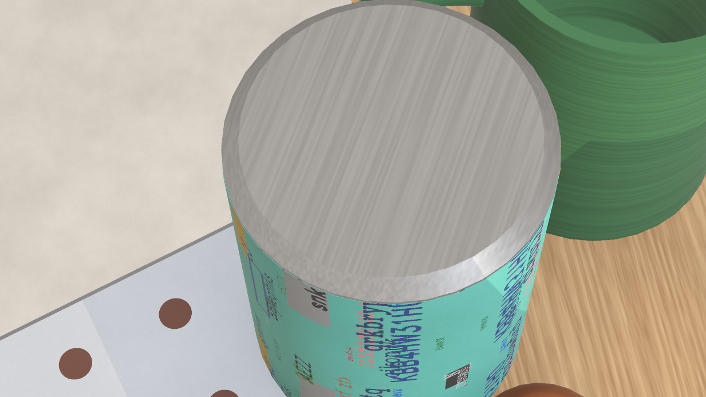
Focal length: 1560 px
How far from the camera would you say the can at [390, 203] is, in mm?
329

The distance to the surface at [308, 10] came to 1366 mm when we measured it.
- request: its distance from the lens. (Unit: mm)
1366

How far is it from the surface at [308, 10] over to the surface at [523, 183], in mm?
1051

